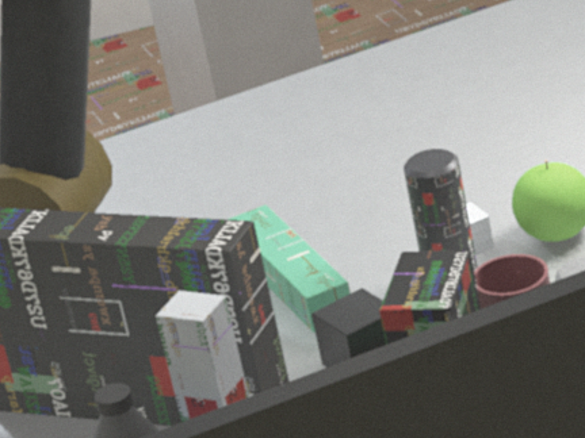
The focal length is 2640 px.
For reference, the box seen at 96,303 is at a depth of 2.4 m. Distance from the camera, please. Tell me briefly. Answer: That's 2.4 m.
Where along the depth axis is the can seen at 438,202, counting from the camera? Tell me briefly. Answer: The camera is 2.51 m from the can seen at 438,202.
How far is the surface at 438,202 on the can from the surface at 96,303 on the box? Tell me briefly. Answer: Straight line: 0.35 m.
